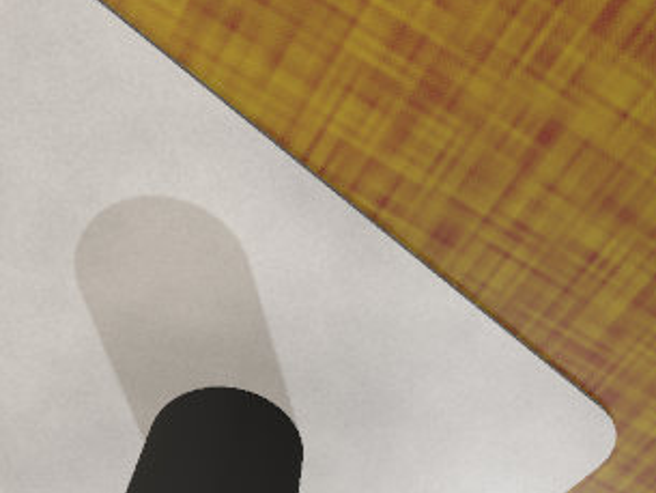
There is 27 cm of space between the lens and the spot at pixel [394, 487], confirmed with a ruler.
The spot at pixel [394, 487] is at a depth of 27 cm.
